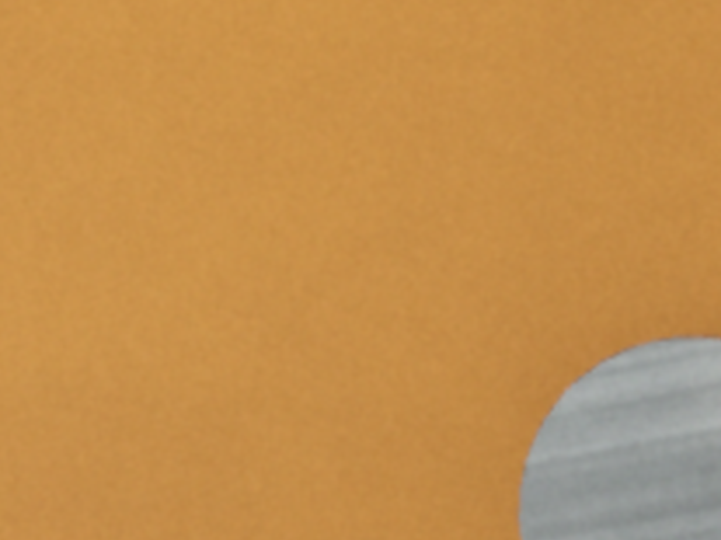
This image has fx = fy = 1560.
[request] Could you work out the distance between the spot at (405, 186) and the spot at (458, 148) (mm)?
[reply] 5
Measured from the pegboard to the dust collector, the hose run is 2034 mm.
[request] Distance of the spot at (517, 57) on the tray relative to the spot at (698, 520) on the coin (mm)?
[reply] 36
